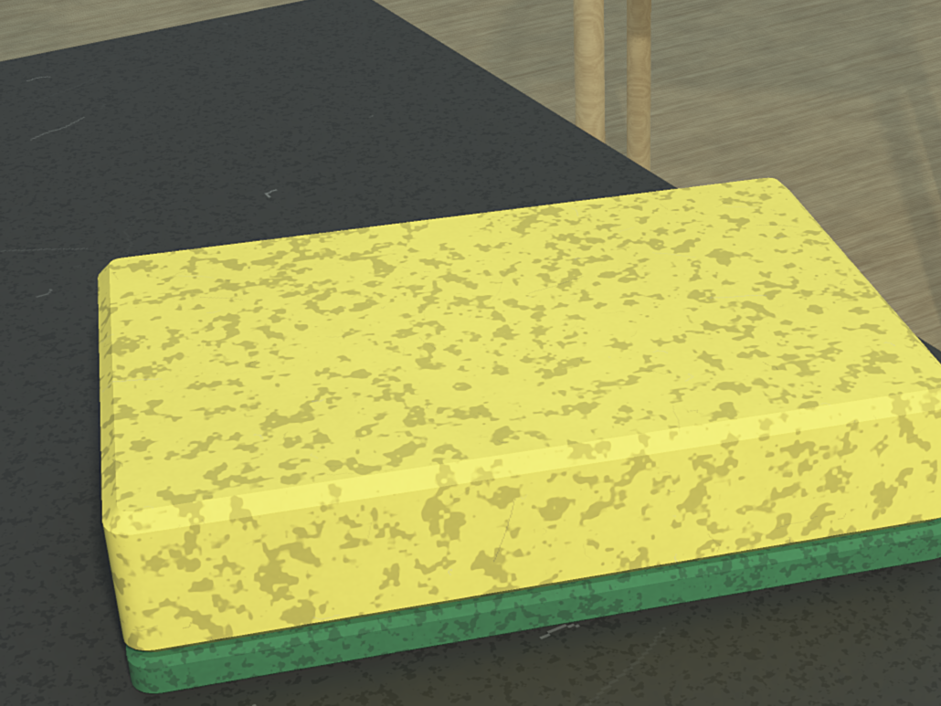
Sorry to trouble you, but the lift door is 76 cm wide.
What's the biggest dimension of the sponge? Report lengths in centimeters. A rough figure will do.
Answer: 11 cm
